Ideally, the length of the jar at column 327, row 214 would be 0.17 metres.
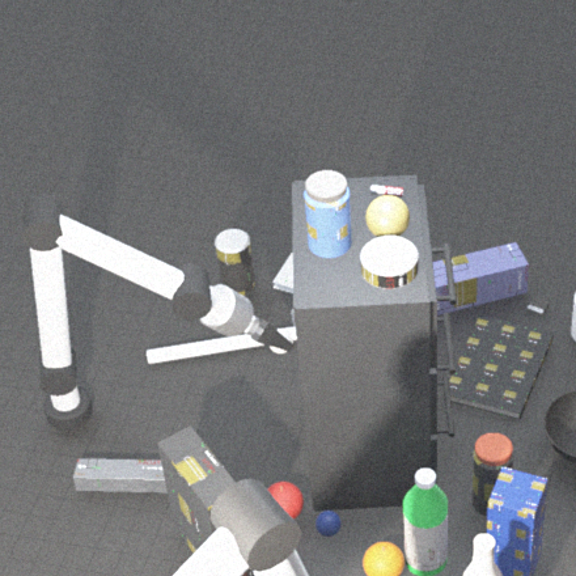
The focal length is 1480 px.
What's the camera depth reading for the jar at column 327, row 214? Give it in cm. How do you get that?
Physical span: about 13.1 cm
Edge pixels: (325, 170), (330, 257)
Span in pixels = sqrt((330 - 325)^2 + (257 - 170)^2) = 87 px
Distance from the camera = focal length * physical span / span in pixels = 1480 * 13.1 / 87 = 222.9 cm
